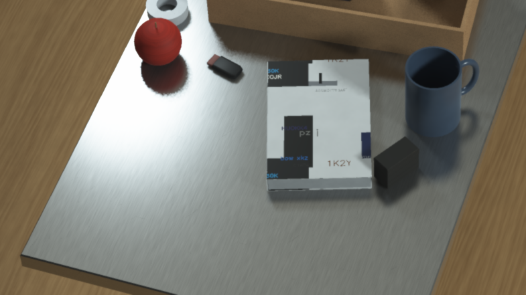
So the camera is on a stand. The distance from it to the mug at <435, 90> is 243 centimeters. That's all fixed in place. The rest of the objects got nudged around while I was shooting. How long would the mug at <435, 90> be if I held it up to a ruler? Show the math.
Distance ~ 243.0 cm, as given
Edges: (417, 132), (450, 50)
Apparent size = sqrt((450 - 417)**2 + (132 - 50)**2) = 88 px
Focal length ~ 2230 px
True size = distance * apparent size / focal length = 243.0 * 88 / 2230 = 9.6 cm
